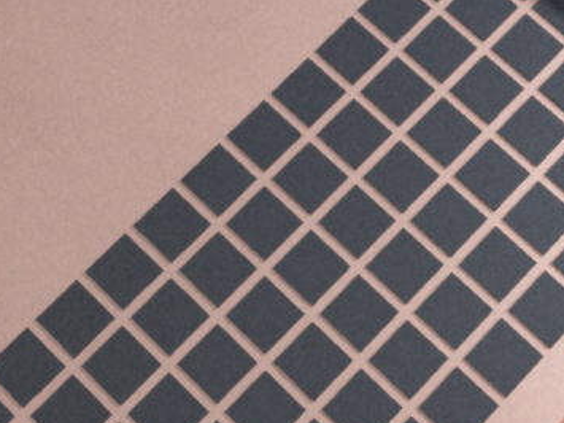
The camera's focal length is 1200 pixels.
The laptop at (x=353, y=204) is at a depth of 34.9 centimeters.
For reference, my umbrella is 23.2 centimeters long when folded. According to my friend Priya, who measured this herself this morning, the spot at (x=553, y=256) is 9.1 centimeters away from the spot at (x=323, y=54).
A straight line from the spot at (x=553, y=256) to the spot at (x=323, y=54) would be 9.1 centimeters long.
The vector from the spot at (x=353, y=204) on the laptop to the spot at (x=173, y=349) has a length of 6.6 centimeters.
